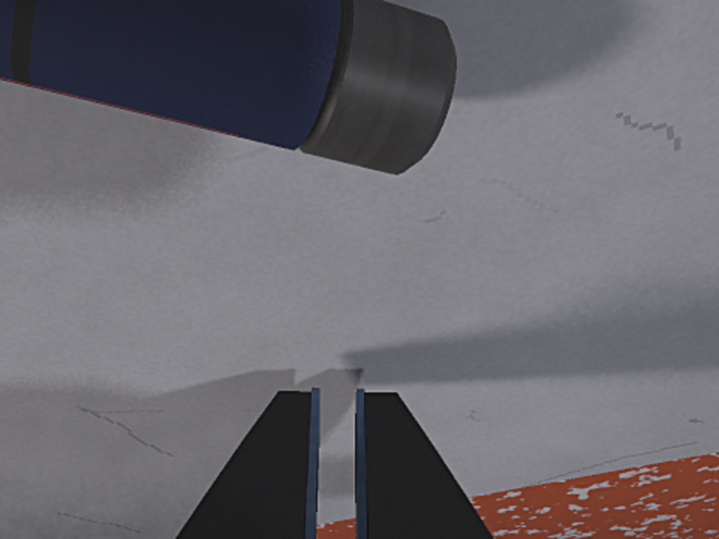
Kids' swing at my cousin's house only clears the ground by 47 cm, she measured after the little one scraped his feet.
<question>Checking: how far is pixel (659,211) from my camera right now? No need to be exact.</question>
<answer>Approximately 8 cm</answer>
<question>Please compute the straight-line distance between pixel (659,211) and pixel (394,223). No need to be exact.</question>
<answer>Approximately 3 cm</answer>
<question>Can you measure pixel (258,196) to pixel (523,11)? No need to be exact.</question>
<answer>Approximately 3 cm</answer>
